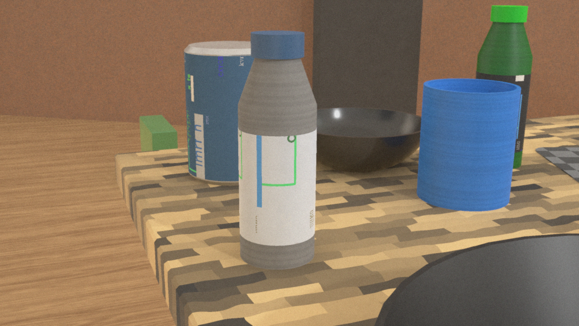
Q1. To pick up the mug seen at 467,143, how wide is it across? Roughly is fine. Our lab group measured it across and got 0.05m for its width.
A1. 0.05m

